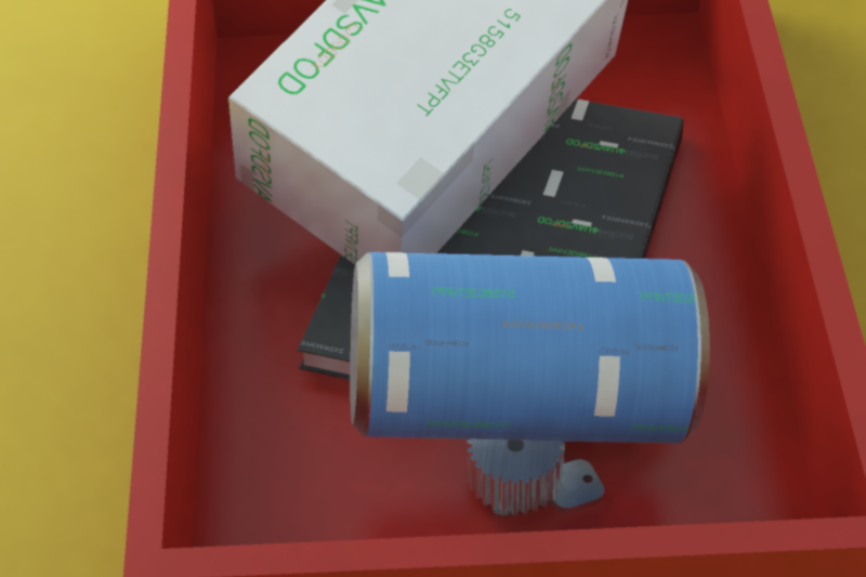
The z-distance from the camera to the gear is 709 millimetres.
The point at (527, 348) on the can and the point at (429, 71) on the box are 156 millimetres apart.
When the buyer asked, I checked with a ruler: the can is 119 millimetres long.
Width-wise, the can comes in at 62 millimetres.
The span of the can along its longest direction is 119 millimetres.
